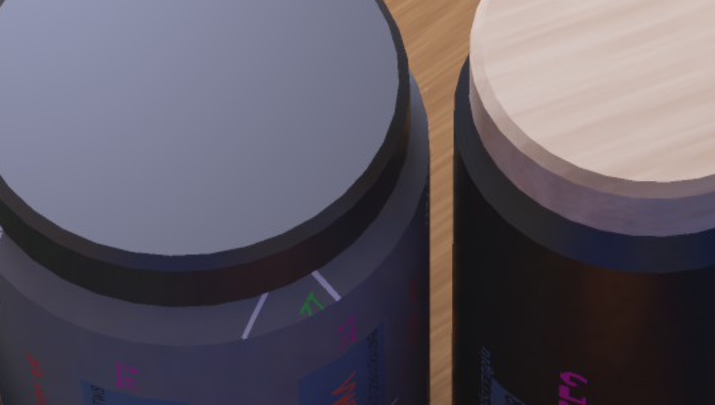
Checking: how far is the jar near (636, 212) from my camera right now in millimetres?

584 millimetres.

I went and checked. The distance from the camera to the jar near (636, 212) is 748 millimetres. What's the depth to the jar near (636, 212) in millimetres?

748 millimetres.

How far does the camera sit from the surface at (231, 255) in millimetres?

765 millimetres.

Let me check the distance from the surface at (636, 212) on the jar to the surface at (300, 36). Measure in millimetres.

96 millimetres.

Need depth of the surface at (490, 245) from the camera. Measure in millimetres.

784 millimetres.

